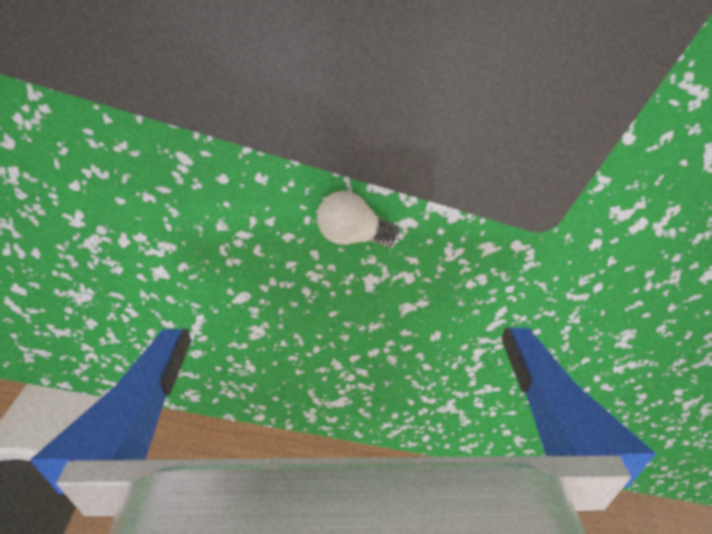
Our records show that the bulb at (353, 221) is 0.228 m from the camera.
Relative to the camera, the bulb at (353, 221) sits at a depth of 0.228 m.
